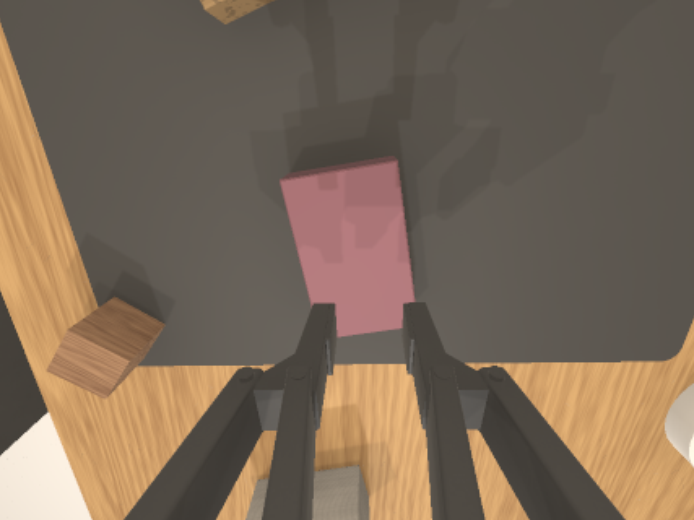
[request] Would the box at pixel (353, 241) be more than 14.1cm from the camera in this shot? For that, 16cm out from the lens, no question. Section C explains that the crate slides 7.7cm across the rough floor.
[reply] Yes
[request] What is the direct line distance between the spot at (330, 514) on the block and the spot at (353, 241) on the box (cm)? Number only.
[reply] 20
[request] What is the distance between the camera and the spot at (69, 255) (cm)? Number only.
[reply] 20.1
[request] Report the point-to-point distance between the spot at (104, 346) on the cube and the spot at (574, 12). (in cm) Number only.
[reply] 28.3
